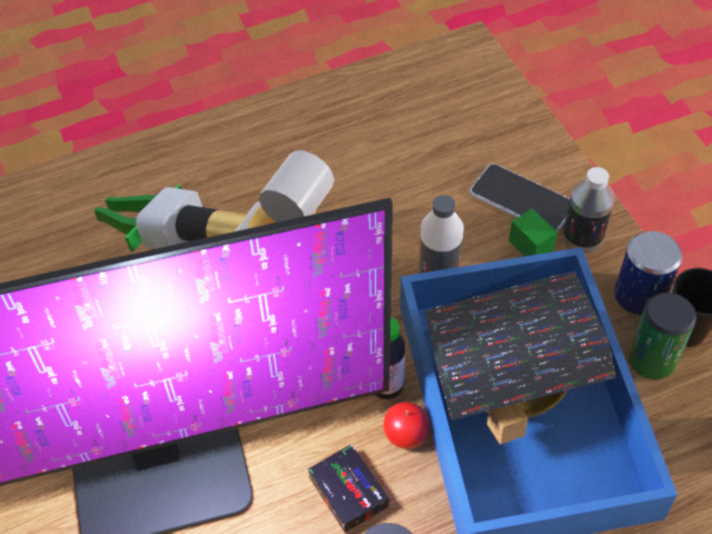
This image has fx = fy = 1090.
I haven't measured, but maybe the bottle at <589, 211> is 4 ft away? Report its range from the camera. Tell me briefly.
Roughly 5 ft from the viewpoint.
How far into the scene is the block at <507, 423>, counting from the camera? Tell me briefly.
Approximately 4.4 ft.
